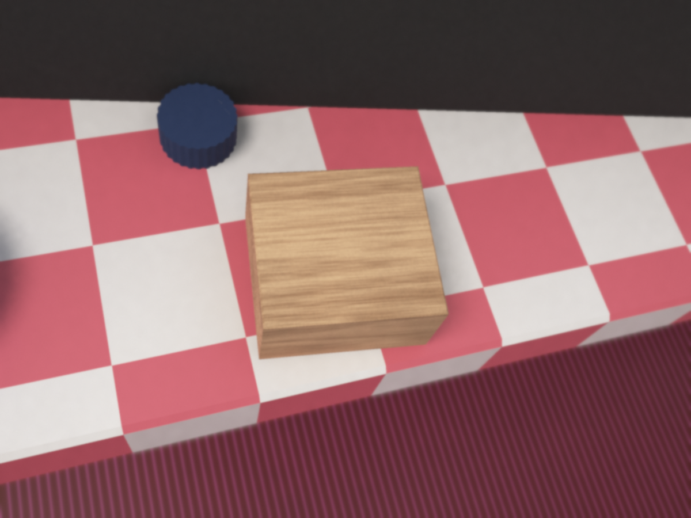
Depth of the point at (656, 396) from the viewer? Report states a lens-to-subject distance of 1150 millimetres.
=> 1150 millimetres
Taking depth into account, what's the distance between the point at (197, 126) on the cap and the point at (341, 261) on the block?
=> 69 millimetres
